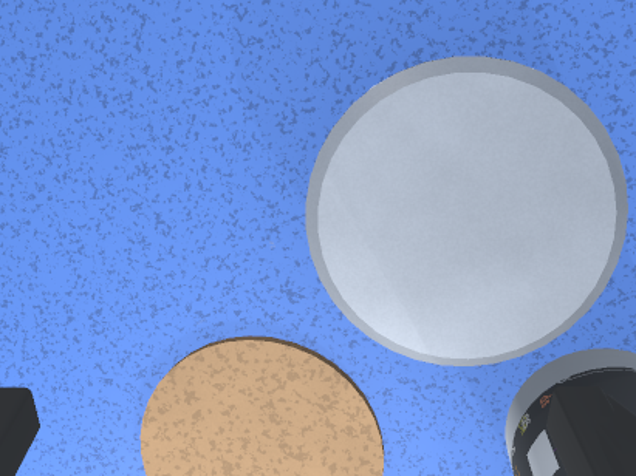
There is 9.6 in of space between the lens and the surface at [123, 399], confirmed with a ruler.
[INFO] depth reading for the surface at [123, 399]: 9.6 in.
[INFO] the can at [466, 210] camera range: 7 in.
